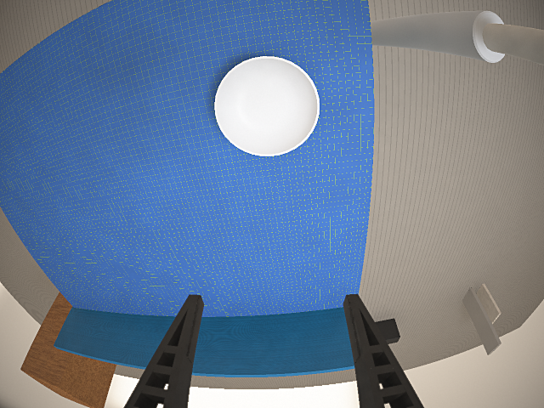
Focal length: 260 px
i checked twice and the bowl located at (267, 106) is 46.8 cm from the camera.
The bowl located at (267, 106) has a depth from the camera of 46.8 cm.
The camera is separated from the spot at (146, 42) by 39.3 cm.
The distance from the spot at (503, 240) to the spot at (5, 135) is 411.1 cm.
